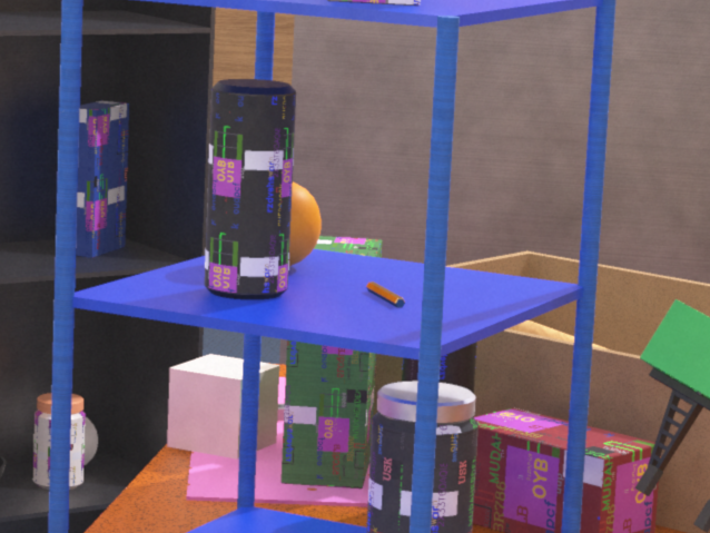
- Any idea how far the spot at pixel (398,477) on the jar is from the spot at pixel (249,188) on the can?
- 0.23 m
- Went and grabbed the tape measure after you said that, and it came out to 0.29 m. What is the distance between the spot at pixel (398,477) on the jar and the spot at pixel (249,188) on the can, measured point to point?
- 0.29 m
